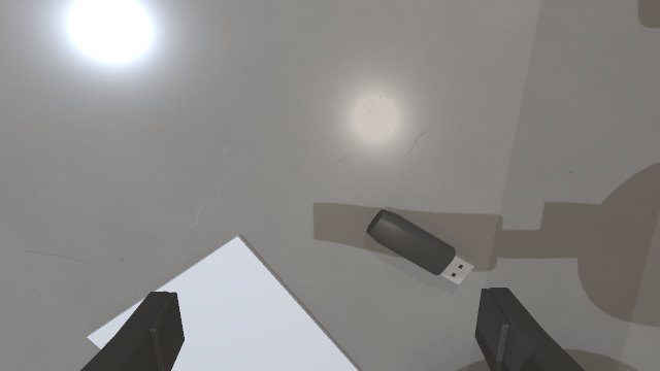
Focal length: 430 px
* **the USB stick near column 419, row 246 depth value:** 19 centimetres
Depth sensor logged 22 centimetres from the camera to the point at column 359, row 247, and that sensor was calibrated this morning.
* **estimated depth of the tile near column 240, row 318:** 23 centimetres
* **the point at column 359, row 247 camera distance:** 22 centimetres
